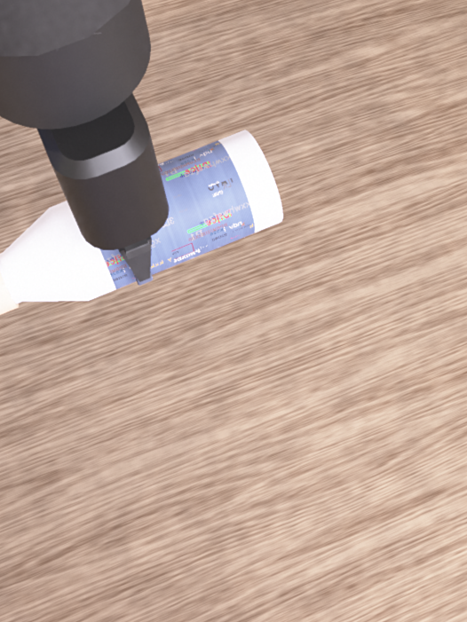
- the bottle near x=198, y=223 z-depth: 0.447 meters.
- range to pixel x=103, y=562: 1.203 meters.
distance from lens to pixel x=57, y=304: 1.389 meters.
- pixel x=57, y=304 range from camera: 1.389 meters.
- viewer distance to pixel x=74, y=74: 0.311 meters.
